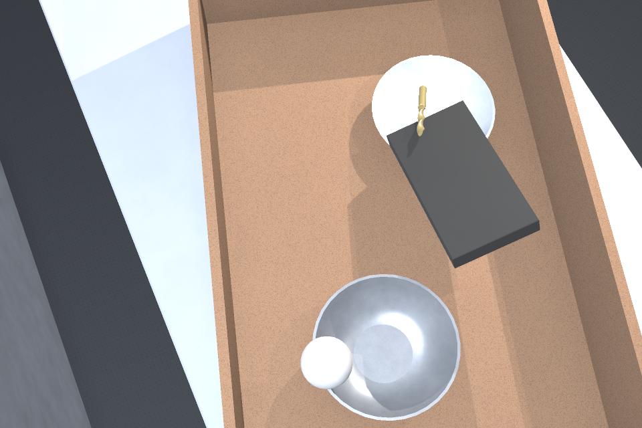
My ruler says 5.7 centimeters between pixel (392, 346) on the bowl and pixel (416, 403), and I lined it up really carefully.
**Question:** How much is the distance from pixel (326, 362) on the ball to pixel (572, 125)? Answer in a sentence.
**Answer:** In the real scene, pixel (326, 362) on the ball and pixel (572, 125) are separated by 28.3 centimeters, point to point.

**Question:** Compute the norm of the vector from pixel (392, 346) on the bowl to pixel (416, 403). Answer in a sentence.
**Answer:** The distance from pixel (392, 346) on the bowl to pixel (416, 403) is 5.7 centimeters.

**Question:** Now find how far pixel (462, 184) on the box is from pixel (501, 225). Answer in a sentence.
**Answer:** As the crow flies, pixel (462, 184) on the box to pixel (501, 225) is 5.2 centimeters.

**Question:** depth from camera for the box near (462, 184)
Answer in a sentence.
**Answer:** The distance between the lens and the box near (462, 184) is 67.7 centimeters.

